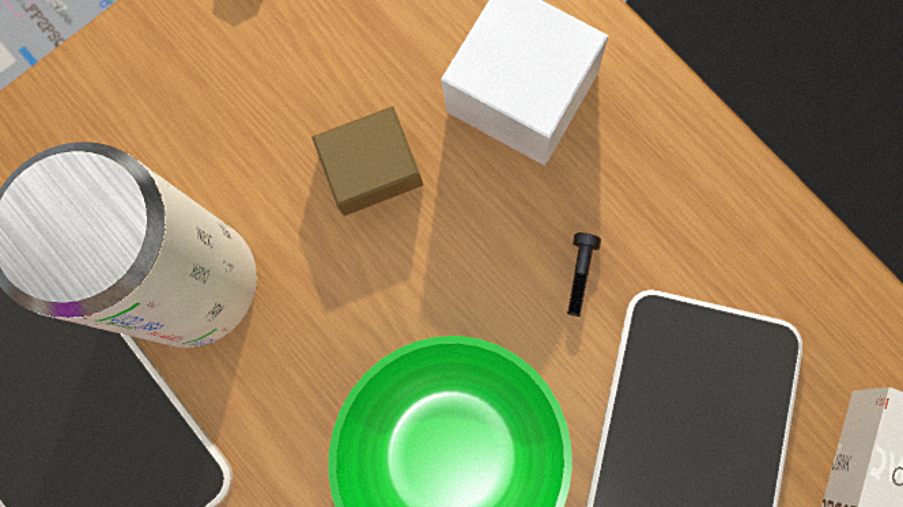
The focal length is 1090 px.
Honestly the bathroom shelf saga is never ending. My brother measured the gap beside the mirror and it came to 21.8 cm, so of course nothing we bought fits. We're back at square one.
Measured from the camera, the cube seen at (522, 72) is 42.6 cm away.
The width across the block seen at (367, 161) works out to 3.5 cm.
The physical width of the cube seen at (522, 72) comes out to 5.2 cm.
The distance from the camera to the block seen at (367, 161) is 44.2 cm.
